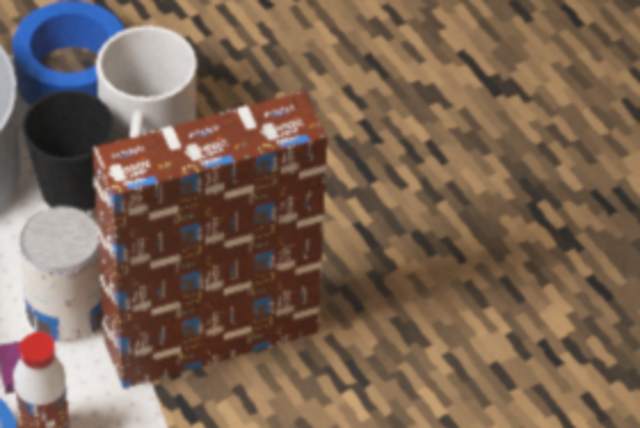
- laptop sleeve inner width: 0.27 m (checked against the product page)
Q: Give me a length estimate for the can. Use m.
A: 0.12
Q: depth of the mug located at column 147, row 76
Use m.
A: 2.6
